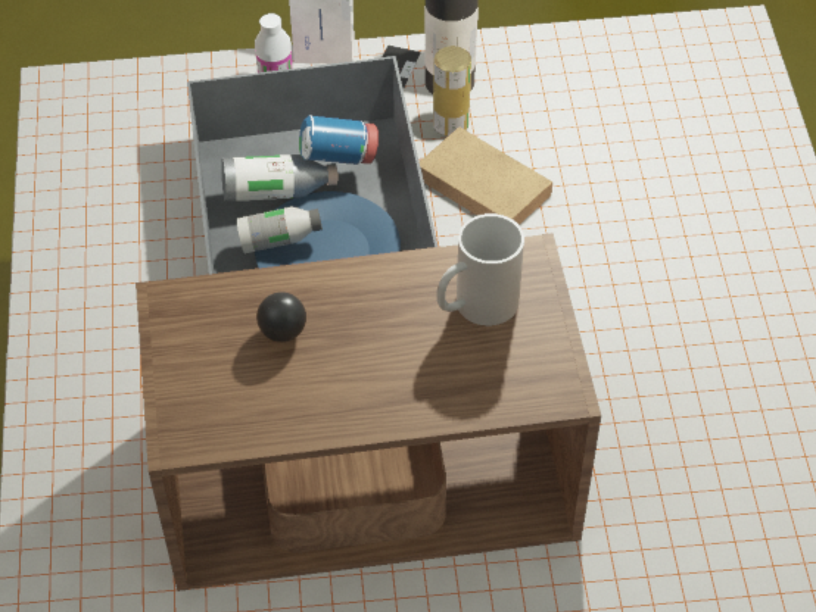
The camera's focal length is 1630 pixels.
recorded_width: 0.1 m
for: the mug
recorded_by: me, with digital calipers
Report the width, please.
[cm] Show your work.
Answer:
Real size = 10.0 cm (given)
So the width is 10.0 cm.
